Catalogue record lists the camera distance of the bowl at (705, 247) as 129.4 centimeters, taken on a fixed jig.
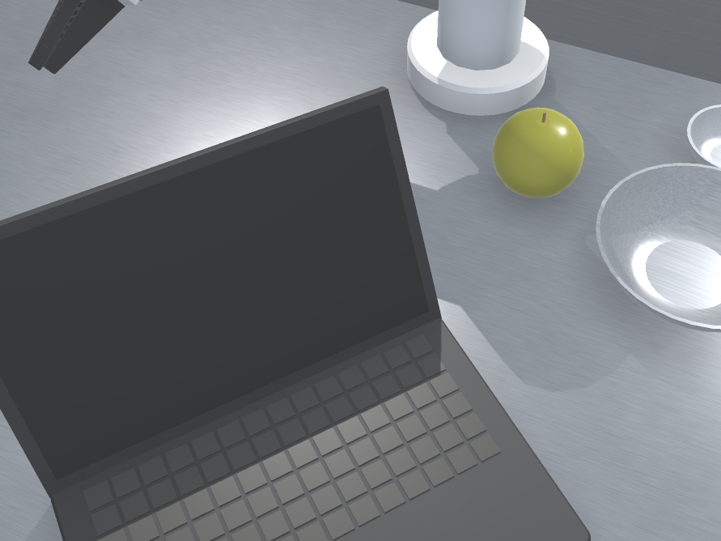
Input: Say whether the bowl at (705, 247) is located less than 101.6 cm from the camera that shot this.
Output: no
